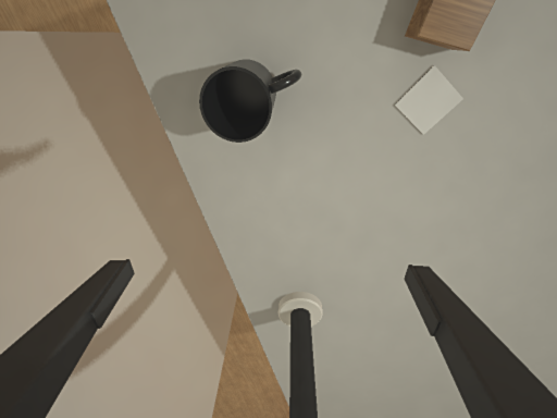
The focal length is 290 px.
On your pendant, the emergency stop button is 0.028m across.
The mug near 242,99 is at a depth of 0.392m.
